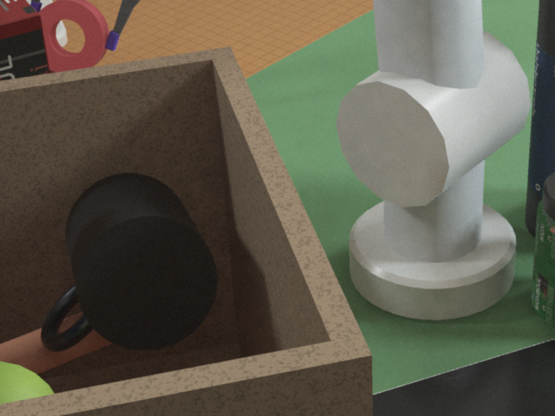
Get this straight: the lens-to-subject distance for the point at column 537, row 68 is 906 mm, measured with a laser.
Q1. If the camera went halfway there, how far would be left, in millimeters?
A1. 453 mm

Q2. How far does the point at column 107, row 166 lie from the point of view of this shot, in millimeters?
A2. roughly 784 mm

